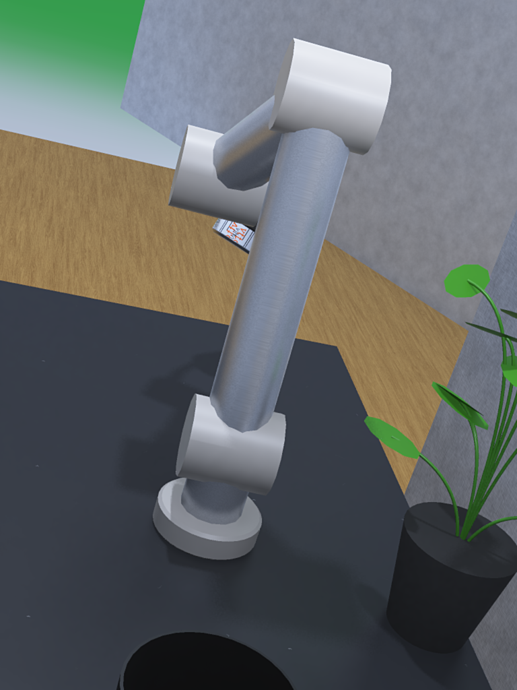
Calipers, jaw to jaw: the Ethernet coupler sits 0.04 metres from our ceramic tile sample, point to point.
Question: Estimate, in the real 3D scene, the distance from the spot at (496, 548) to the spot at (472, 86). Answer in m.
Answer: Around 3.4 metres.

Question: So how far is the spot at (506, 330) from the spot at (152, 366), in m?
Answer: ~0.62 metres

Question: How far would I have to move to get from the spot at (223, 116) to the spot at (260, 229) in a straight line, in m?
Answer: It's about 4.37 metres.

